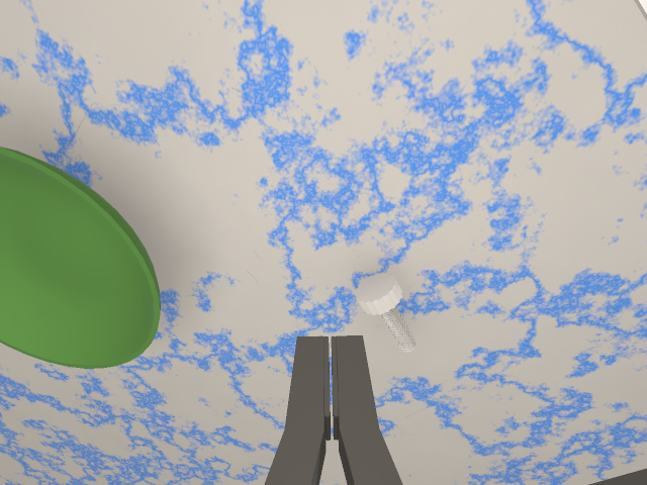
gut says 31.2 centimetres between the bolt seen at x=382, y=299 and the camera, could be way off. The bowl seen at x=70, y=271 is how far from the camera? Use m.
0.208
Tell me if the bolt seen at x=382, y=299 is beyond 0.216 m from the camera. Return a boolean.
False
